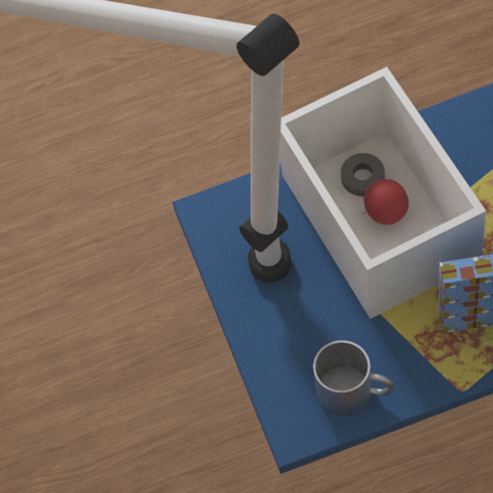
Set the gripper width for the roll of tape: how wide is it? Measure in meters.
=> 0.07 metres.
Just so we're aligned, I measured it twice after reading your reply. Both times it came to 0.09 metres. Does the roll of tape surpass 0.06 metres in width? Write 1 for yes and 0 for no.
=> 1
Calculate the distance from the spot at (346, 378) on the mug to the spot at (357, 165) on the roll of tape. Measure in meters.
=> 0.45 metres.
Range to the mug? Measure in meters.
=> 2.89 metres.
